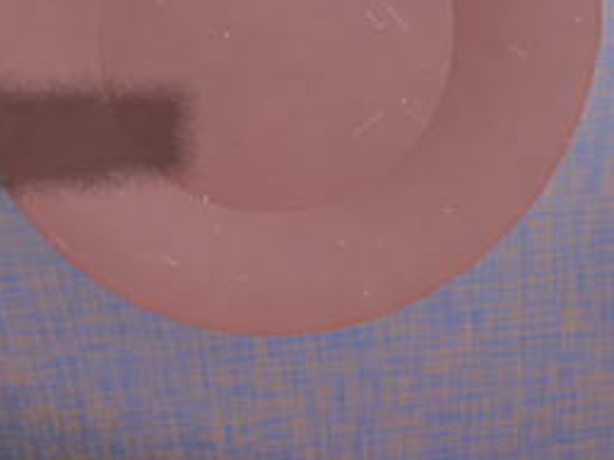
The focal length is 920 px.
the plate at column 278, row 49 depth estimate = 35 cm
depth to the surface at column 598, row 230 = 39.4 cm
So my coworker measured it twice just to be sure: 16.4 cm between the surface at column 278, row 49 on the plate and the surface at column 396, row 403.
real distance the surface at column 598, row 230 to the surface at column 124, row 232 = 18.9 cm
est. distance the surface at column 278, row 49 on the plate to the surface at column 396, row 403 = 16.4 cm
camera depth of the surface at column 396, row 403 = 40.7 cm
